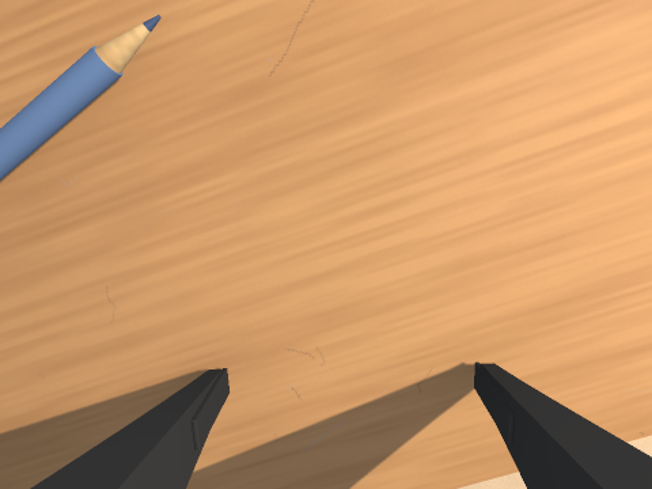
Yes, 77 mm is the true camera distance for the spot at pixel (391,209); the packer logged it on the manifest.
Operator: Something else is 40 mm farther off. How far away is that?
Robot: It works out to 117 mm.
